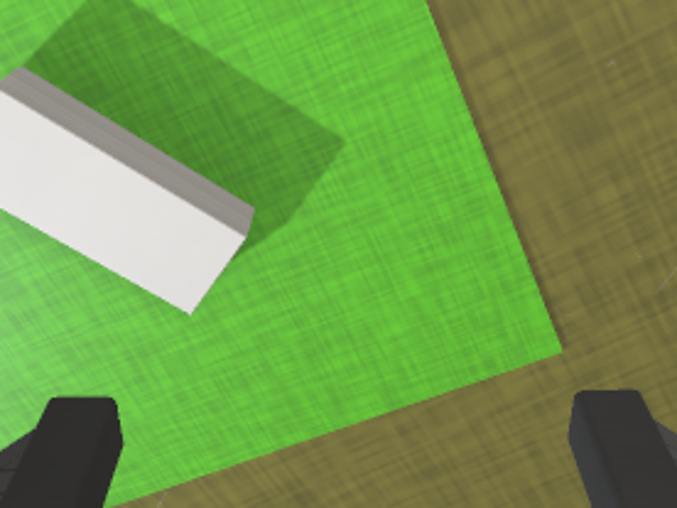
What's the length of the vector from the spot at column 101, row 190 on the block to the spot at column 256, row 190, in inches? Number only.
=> 2.6
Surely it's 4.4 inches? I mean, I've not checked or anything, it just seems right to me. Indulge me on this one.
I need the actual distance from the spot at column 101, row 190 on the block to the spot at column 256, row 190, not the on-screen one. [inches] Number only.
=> 2.6
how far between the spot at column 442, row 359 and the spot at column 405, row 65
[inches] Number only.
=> 5.8
